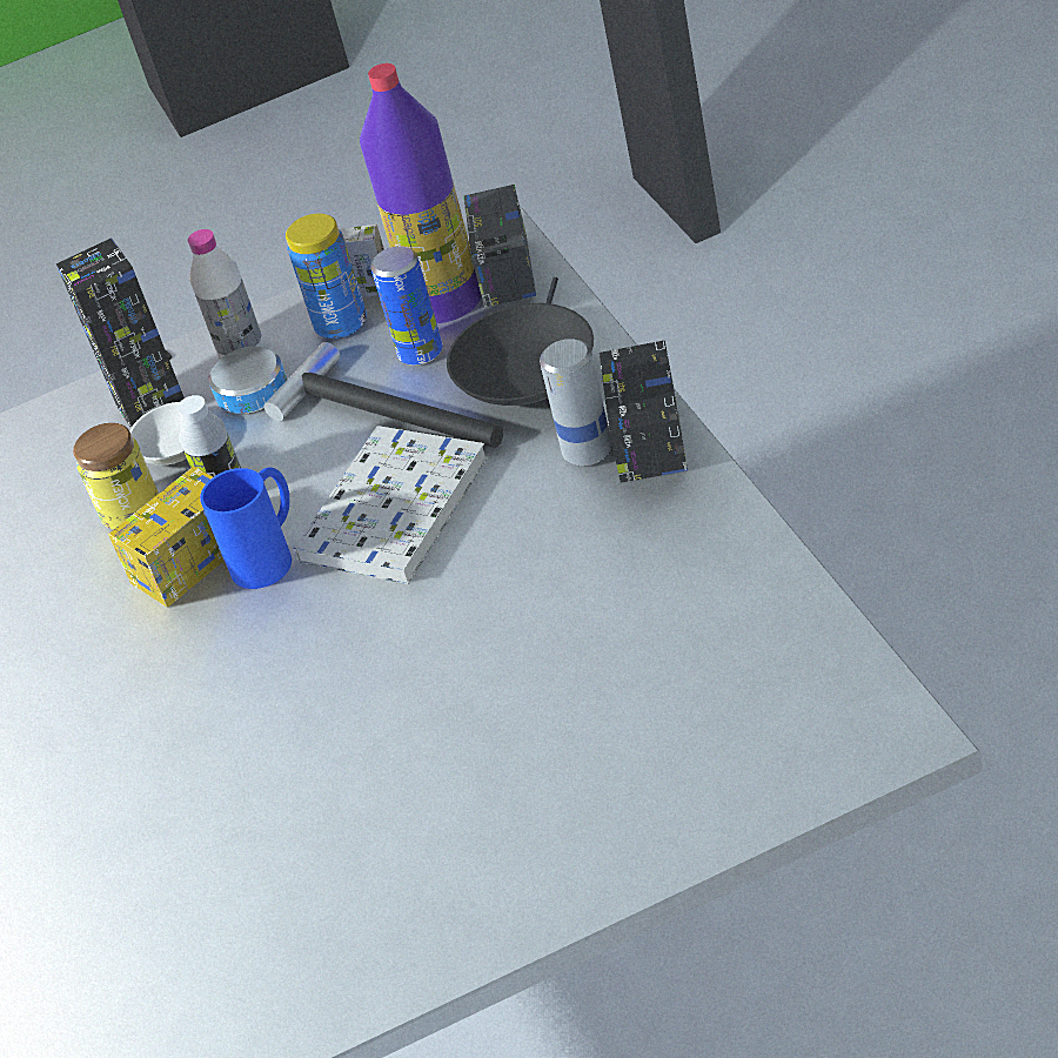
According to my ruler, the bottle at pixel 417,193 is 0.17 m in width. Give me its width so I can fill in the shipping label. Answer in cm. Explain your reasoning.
Real size: about 17.0 cm (your figure)
There's nothing to calculate: the width is 17.0 cm.
